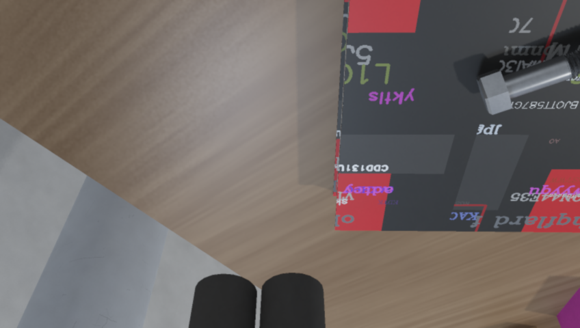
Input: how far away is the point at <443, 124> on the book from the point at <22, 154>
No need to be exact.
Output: approx 0.59 m
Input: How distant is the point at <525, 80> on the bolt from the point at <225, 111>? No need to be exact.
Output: Somewhere around 0.11 m.
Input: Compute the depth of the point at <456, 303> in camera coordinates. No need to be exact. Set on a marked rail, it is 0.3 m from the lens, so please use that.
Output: The stated value is 0.3 m.
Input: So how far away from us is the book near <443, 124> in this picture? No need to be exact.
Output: 0.18 m from the camera.
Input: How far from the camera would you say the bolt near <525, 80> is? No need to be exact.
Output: 0.15 m.
